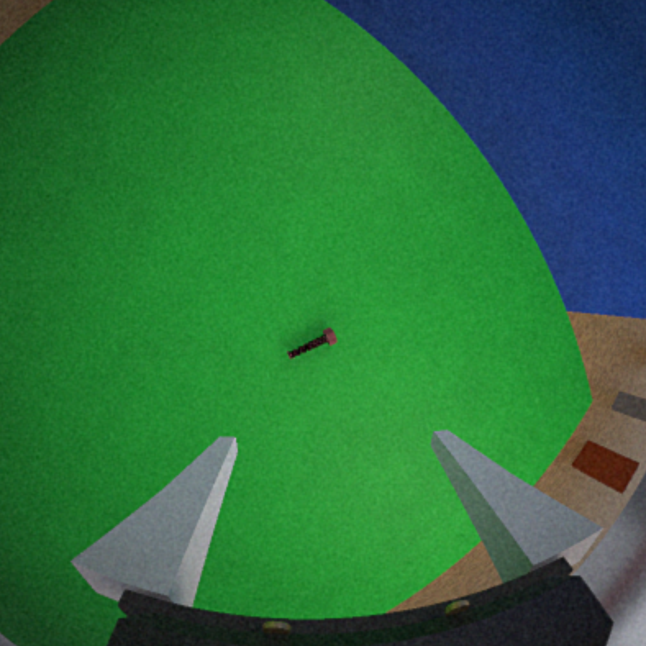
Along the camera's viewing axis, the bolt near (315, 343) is 24 cm out.
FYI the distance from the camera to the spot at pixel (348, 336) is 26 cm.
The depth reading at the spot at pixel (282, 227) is 24 cm.
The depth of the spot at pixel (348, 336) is 26 cm.
